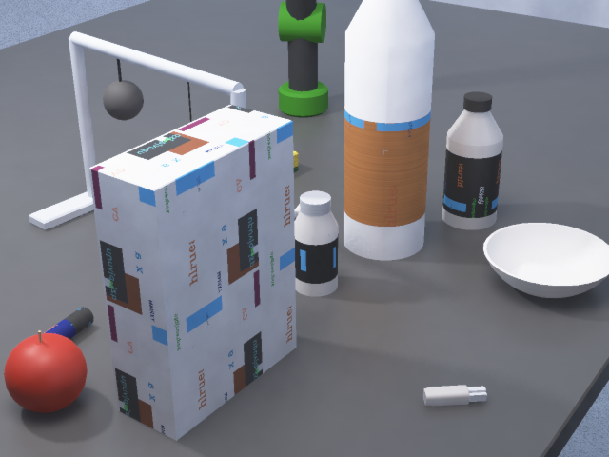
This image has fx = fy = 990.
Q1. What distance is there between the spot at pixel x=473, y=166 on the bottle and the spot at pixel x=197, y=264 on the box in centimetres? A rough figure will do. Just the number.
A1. 42

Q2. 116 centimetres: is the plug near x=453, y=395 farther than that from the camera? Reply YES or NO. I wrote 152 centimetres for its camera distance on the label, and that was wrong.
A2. NO

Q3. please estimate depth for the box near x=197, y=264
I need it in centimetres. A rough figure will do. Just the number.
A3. 75

